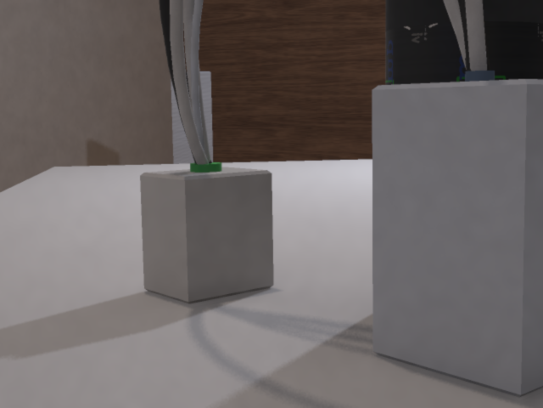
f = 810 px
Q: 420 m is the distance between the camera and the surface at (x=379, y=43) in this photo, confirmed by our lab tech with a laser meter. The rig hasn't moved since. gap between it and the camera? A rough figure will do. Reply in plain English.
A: That 420 m doesn't fit this picture. I'd estimate 3.59 m.
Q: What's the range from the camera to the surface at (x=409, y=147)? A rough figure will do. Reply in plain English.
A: About 0.35 m from the camera.
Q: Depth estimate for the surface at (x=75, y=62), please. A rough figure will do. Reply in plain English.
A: 3.29 m from the camera.
